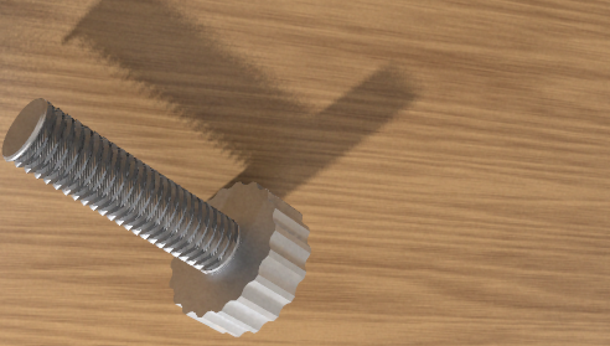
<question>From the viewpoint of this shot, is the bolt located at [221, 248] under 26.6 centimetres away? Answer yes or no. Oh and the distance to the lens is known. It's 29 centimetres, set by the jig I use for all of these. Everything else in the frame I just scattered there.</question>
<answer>no</answer>
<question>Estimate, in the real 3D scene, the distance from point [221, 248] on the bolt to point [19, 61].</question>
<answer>10.2 centimetres</answer>
